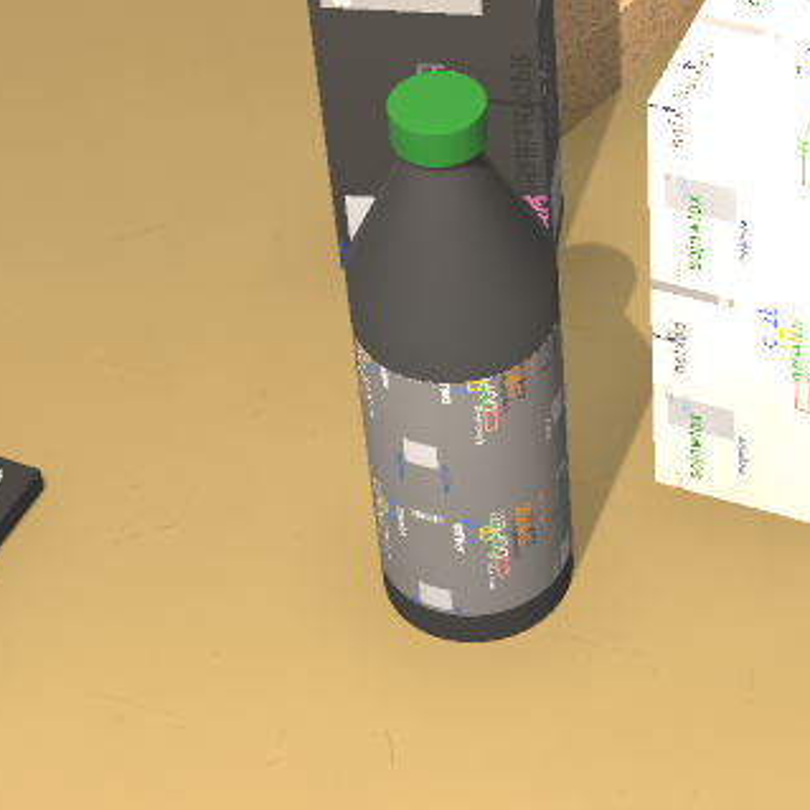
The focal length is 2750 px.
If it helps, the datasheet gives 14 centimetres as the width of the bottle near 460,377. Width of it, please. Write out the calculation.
Actual size = 14.0 cm (your figure)
Answer: 14.0 cm
